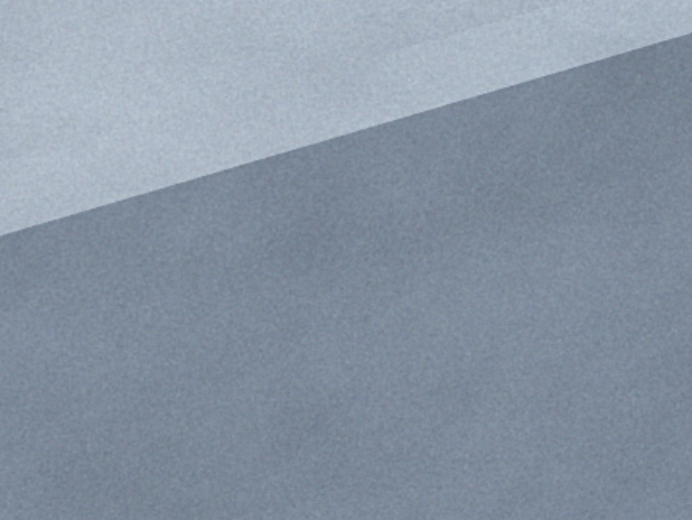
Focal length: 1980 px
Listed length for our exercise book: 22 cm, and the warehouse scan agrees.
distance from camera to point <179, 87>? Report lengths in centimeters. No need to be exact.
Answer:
Approximately 33 cm.
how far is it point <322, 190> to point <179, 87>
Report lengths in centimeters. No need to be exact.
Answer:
Approximately 3 cm.
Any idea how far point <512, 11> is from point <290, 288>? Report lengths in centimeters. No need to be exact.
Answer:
Approximately 6 cm.
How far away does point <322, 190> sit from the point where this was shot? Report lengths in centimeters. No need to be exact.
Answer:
Approximately 32 cm.
